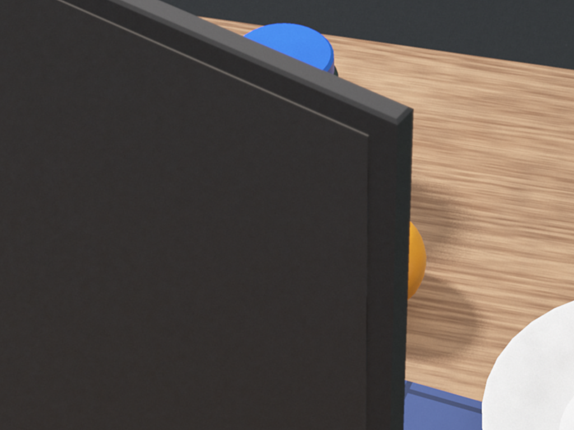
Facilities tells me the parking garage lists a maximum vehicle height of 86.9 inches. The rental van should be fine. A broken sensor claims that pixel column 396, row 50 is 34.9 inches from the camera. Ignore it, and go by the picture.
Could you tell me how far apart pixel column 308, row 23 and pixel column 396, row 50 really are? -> About 52.8 inches apart.
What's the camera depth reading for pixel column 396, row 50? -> Roughly 48.4 inches from the viewpoint.
